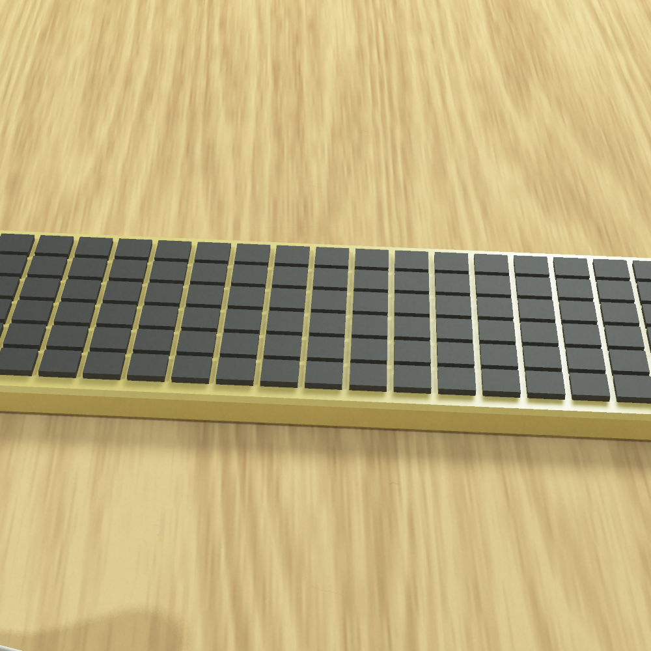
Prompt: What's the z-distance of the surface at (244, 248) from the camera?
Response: 80.2 cm from the camera.

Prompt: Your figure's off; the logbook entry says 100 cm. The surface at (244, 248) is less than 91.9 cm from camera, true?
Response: No

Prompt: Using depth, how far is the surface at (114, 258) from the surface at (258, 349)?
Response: I get 12.7 cm.

